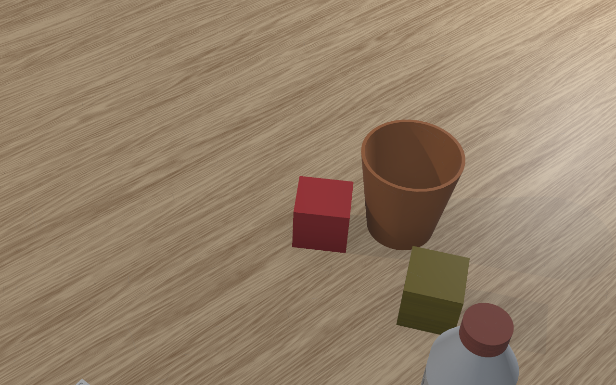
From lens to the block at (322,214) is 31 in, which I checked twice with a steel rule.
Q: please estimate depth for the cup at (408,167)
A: 33.3 in
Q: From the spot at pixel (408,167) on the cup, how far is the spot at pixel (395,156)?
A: 0.8 in
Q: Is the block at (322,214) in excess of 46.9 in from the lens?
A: no
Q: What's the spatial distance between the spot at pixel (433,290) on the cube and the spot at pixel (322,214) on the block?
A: 5.4 in
